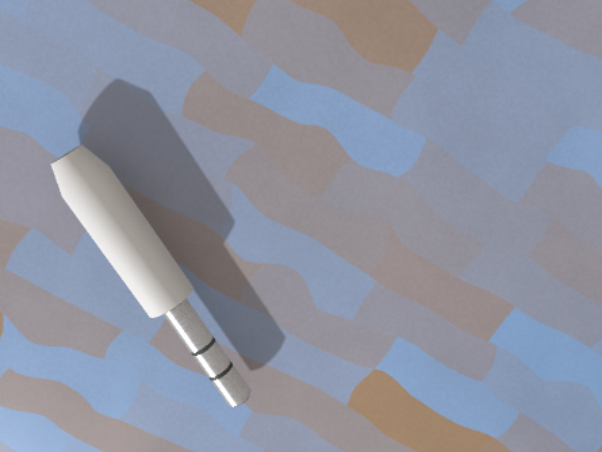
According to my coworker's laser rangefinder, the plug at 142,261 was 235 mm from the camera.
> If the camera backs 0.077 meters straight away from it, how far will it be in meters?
0.312
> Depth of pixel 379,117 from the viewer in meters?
0.232
